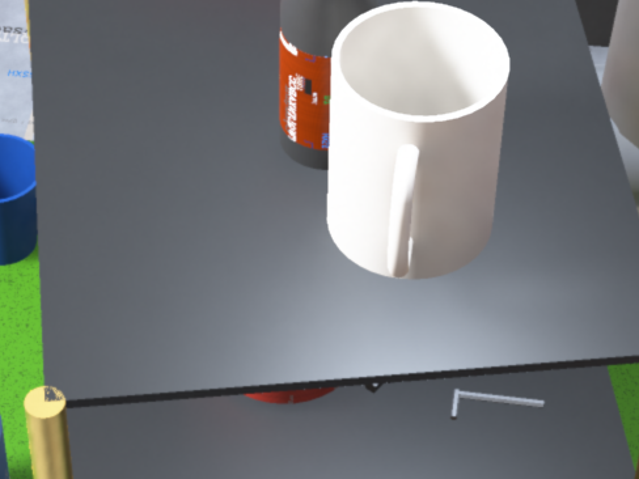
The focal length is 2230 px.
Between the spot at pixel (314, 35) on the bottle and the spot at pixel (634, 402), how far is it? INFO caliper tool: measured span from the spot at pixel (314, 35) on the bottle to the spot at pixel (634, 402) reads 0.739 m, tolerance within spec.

0.739 m

